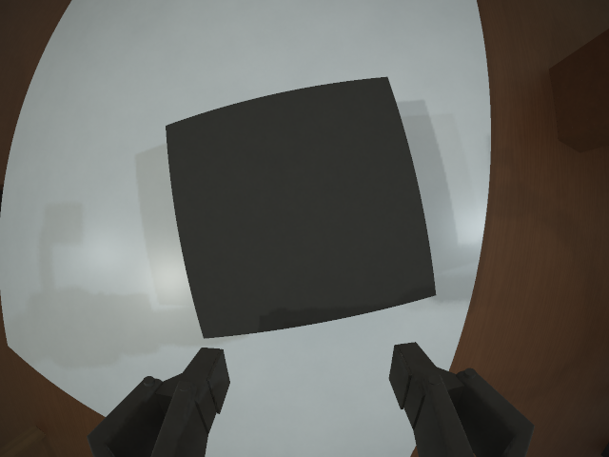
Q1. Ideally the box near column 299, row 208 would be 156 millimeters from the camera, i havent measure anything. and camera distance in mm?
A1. 136

